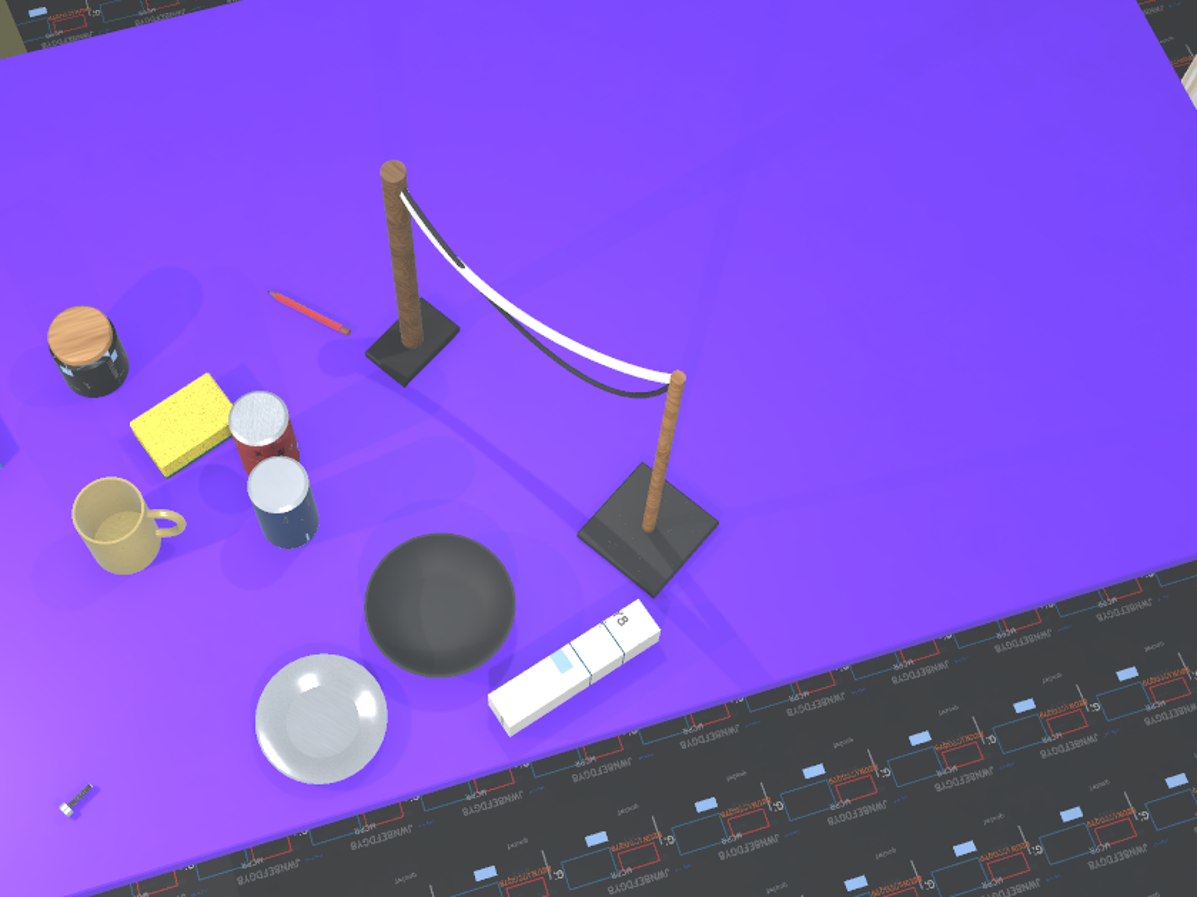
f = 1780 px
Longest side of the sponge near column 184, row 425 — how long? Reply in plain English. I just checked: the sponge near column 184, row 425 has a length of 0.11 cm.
That 0.11 cm doesn't fit this picture. I'd estimate 0.11 meters.

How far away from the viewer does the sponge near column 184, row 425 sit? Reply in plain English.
Close to 2.03 meters.

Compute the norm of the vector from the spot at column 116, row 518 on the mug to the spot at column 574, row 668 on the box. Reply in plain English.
It's about 0.55 meters.

